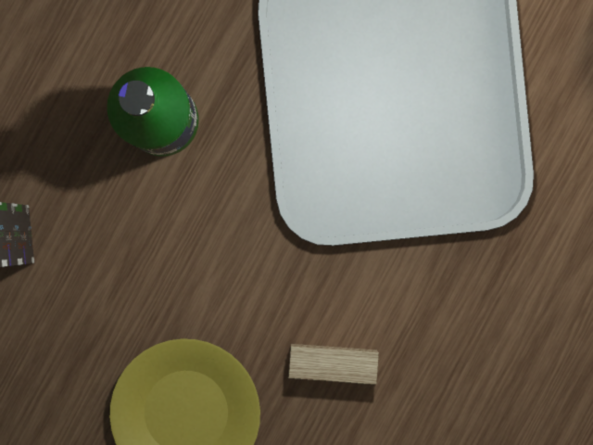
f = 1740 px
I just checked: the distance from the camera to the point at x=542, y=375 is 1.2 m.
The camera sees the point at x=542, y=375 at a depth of 1.2 m.
